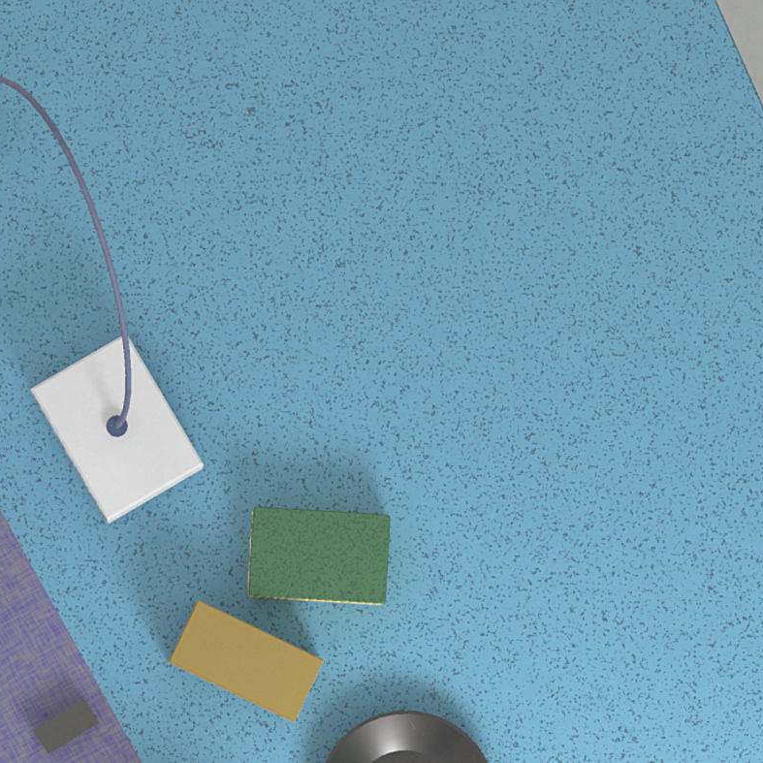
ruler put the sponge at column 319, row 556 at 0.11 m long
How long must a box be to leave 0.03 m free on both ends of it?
Going by the figure you gave, it's 0.17 m.
